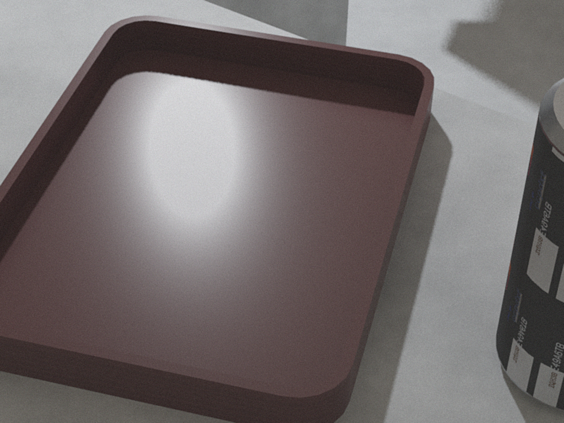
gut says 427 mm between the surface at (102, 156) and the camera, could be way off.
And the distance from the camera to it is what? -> It's about 578 mm away.
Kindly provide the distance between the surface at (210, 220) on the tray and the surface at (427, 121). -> Around 123 mm.
